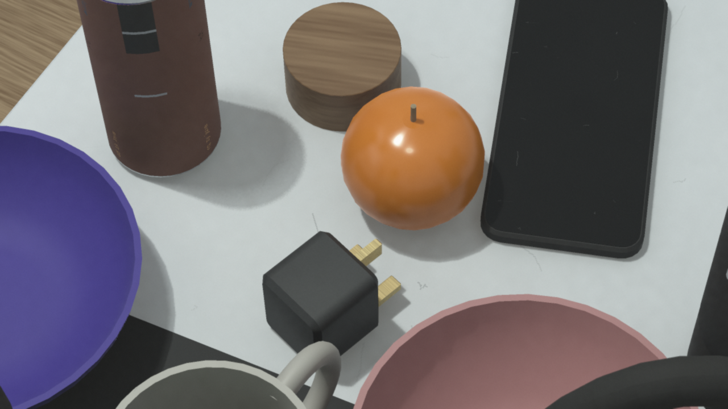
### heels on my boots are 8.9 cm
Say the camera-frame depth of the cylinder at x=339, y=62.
85.7 cm

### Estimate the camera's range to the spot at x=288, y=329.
79.4 cm

